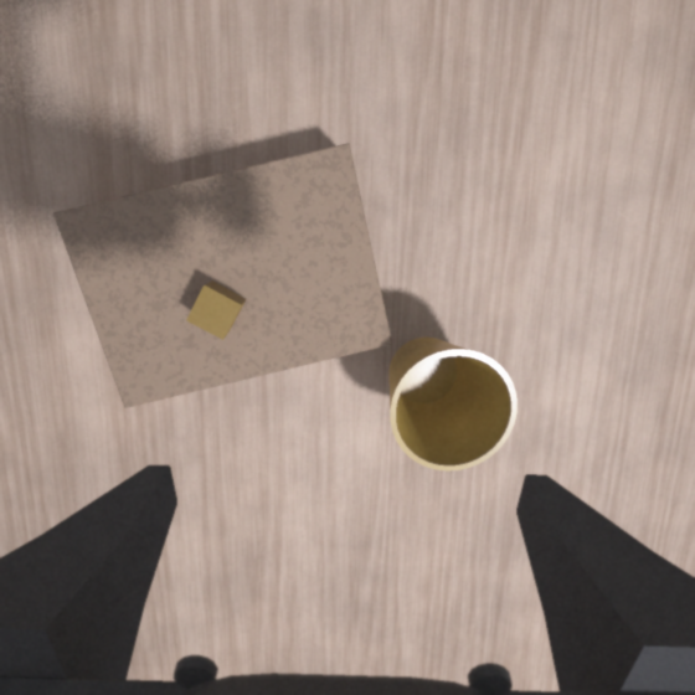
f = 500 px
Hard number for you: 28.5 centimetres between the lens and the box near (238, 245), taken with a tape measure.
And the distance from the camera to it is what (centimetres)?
That's 28.5 centimetres.
